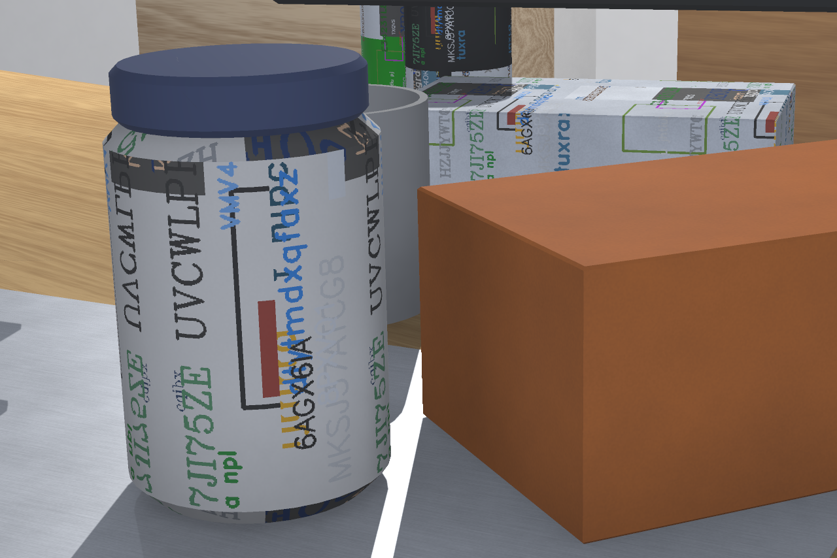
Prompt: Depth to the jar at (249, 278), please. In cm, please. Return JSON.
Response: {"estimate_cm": 39.3}

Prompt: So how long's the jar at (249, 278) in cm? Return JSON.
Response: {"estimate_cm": 12.9}

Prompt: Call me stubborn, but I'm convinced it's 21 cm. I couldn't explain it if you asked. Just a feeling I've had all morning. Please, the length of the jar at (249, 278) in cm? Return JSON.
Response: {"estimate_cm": 12.9}

